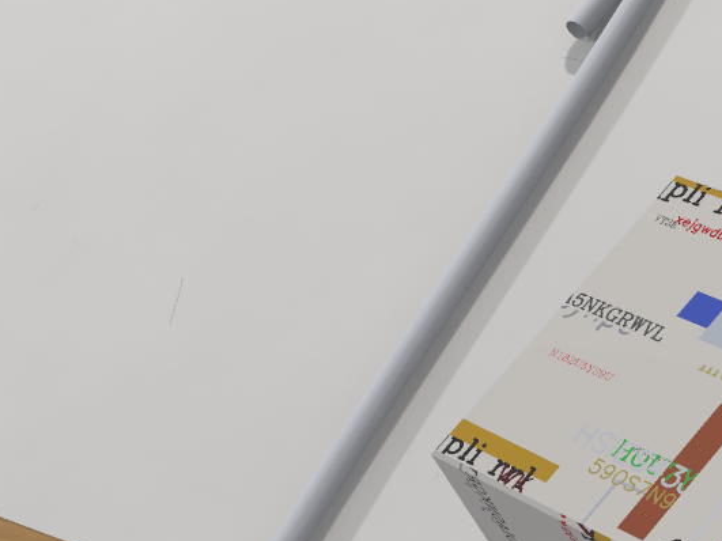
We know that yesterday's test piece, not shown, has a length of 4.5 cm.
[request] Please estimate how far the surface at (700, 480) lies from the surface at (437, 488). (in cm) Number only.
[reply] 12.5
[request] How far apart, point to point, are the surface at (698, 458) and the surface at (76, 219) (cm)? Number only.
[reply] 26
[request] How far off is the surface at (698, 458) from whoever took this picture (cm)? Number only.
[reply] 36.9
